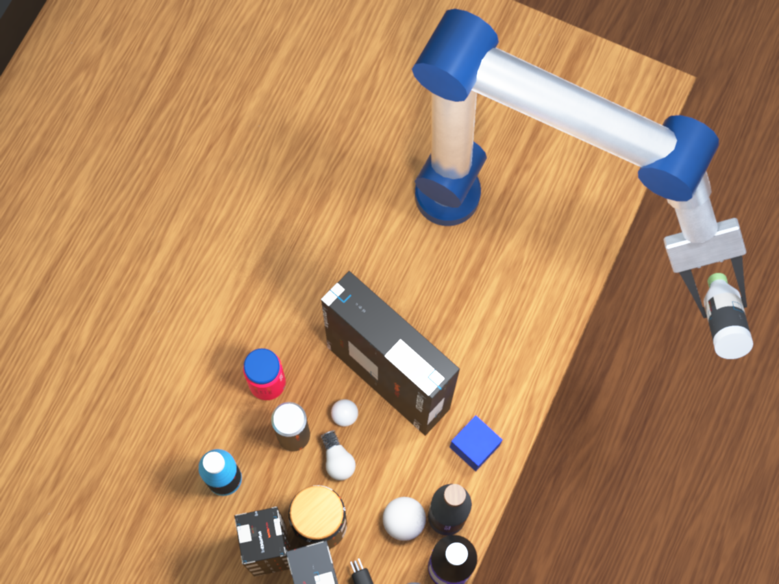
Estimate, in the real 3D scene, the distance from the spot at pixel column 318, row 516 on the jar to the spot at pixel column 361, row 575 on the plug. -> 0.14 m
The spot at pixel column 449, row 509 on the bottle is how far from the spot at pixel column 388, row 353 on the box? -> 0.25 m
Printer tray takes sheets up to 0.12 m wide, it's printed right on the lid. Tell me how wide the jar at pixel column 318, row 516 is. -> 0.09 m
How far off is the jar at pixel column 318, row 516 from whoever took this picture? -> 2.01 m
